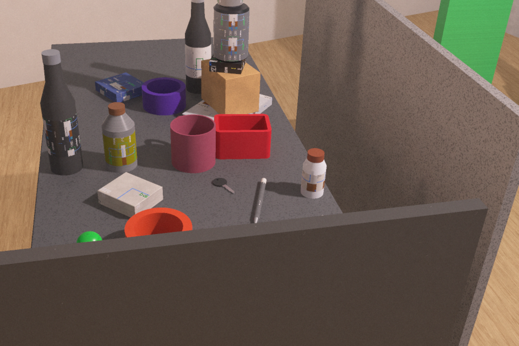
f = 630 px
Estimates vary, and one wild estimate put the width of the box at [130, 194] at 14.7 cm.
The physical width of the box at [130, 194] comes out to 9.3 cm.
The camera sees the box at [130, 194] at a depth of 107.7 cm.
